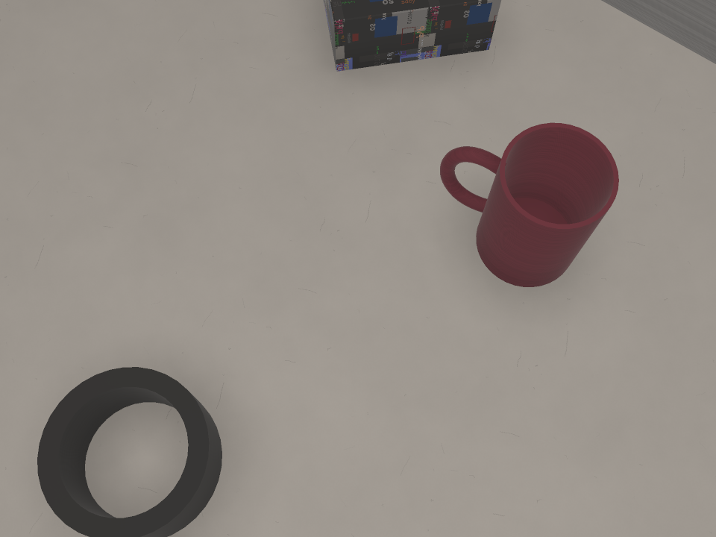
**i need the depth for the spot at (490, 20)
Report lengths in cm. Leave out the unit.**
58.6

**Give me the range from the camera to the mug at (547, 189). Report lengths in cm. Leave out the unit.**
55.3

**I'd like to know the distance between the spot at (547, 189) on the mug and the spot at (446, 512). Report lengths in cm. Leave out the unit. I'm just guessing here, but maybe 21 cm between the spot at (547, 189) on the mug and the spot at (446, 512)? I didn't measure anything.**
22.9

